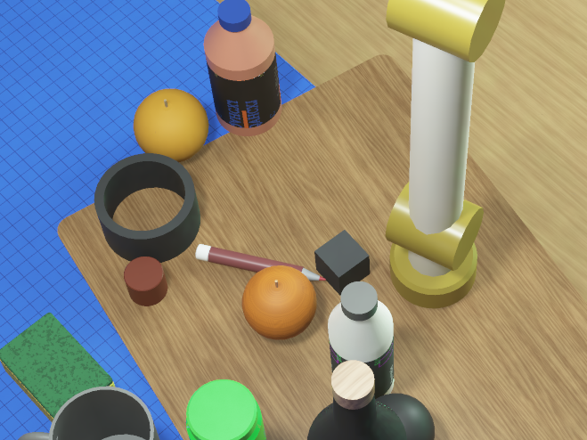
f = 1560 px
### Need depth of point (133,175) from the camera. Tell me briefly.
The camera sees point (133,175) at a depth of 59 inches.

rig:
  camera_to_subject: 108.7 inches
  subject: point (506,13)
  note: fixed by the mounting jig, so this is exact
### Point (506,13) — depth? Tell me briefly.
Along the camera's viewing axis, point (506,13) is 108.7 inches out.

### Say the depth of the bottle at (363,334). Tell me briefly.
Relative to the camera, the bottle at (363,334) sits at a depth of 50.5 inches.

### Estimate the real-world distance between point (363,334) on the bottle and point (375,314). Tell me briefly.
As the crow flies, point (363,334) on the bottle to point (375,314) is 0.7 inches.

